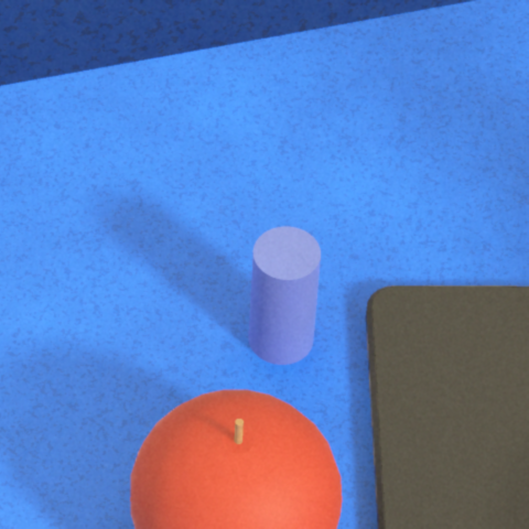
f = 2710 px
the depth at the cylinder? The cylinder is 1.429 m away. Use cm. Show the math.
Depth = 142.9 cm (from the question)
Answer: 142.9 cm
